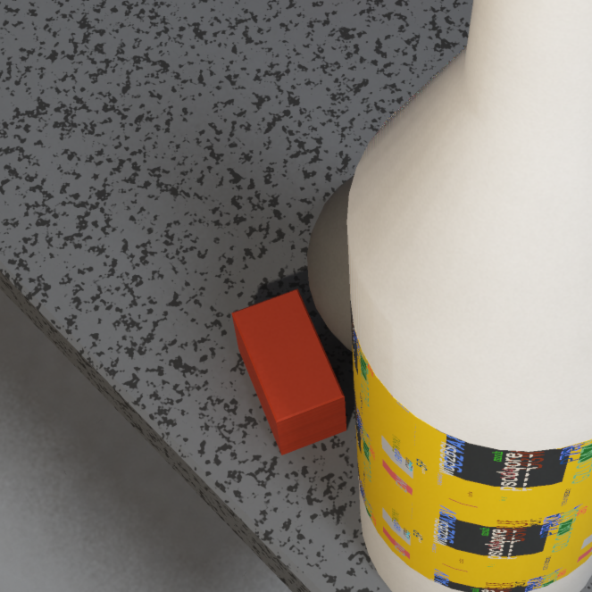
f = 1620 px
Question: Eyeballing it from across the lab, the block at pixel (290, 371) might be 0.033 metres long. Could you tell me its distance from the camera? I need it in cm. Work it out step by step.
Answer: Physical span ≈ 4.6 cm
Edge pixels: (262, 302), (318, 440)
Span in pixels = √((318 − 262)² + (440 − 302)²) = 149 px
Depth = focal length × physical span / span in pixels = 1620 × 4.6 / 149 = 50.0 cm
